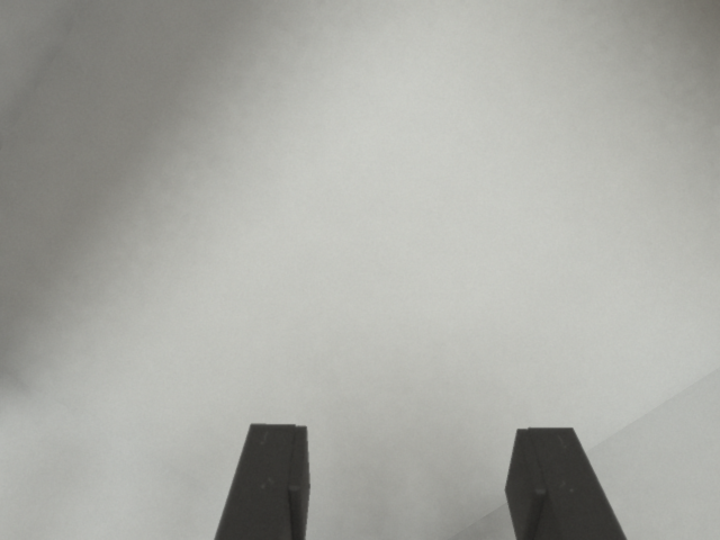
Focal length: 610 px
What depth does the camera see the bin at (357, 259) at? 7.4 inches
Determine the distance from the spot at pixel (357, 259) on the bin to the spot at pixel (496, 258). 1.7 inches
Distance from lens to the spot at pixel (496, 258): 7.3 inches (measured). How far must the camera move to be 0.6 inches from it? 6.7 inches
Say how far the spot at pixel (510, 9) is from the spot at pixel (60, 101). 4.7 inches
